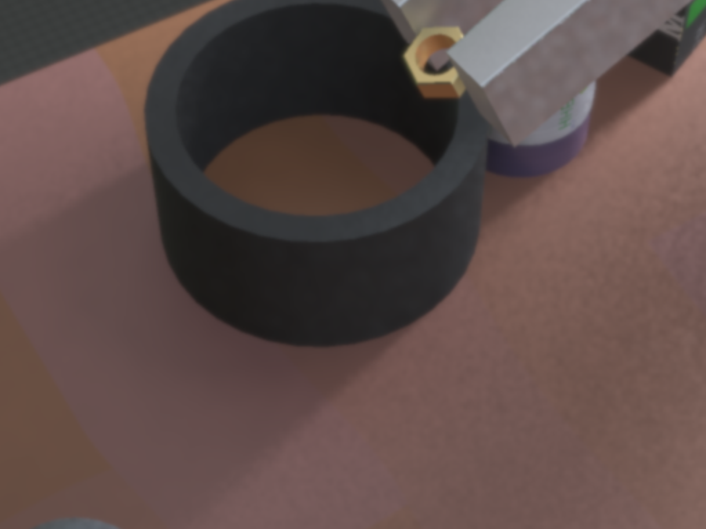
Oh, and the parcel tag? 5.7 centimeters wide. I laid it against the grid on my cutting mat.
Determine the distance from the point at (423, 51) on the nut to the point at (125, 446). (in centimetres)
22.5
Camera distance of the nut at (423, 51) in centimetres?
27.4
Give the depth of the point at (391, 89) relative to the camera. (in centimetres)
52.1
